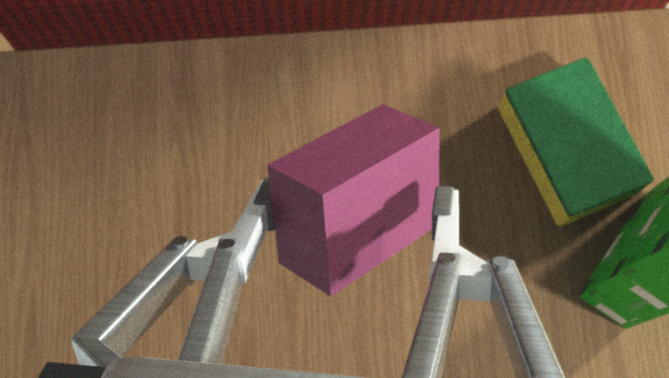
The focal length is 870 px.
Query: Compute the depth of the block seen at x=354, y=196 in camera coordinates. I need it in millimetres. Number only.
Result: 269
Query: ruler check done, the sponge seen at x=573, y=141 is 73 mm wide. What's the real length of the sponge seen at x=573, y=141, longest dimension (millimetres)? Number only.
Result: 104
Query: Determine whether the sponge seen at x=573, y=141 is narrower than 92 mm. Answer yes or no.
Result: Yes
